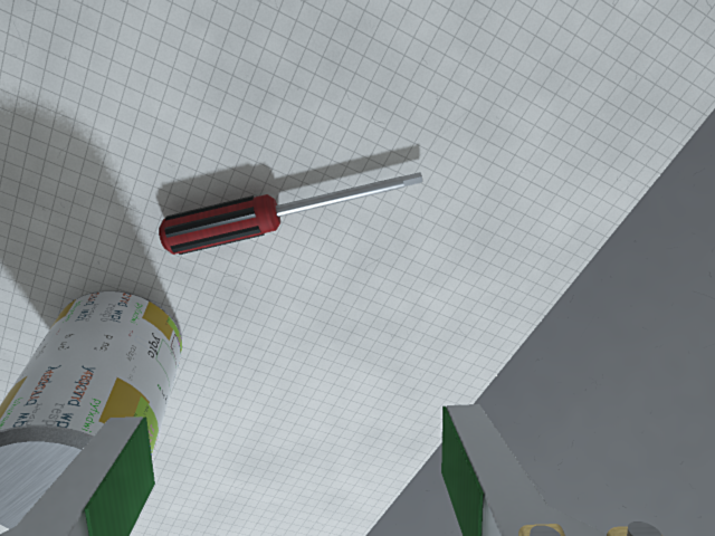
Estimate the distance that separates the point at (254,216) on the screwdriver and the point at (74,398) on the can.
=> around 11.7cm
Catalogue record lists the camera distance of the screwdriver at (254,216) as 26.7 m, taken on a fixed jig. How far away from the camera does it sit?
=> I think there's been a mix-up: it looks like 26.7cm, not 26.7 m.
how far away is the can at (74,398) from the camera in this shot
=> around 22.7cm
